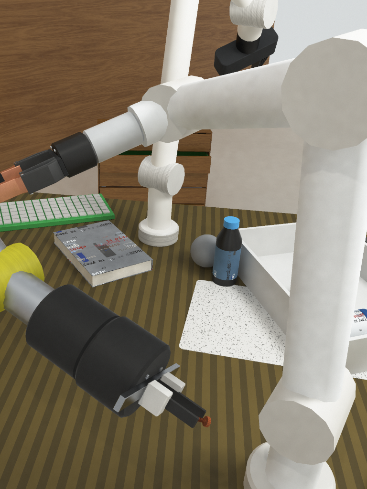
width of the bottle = 1.9 inches
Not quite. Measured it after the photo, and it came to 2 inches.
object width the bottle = 2 inches
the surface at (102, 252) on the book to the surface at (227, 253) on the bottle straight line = 10.6 inches
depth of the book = 43.6 inches
